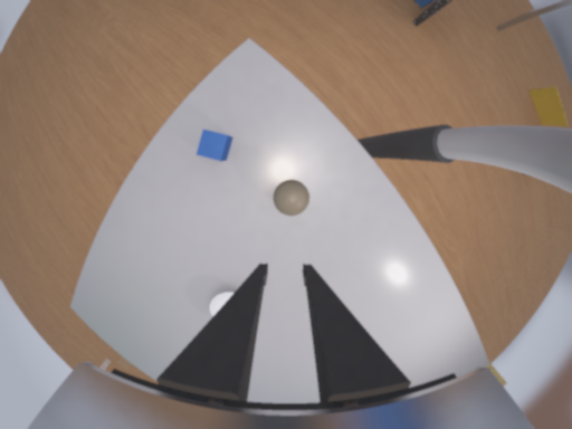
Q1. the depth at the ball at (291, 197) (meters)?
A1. Around 0.375 metres.

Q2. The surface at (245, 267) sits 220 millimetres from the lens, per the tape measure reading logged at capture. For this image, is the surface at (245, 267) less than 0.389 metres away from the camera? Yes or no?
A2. yes

